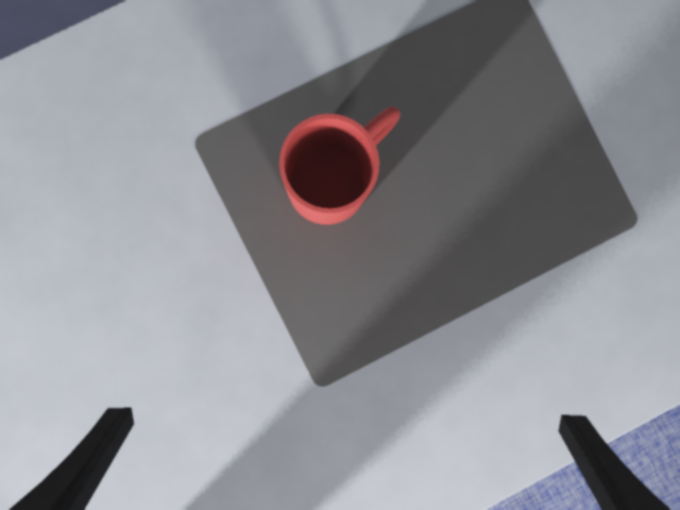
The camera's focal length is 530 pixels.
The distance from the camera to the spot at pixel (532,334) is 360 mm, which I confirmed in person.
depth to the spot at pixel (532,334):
360 mm.
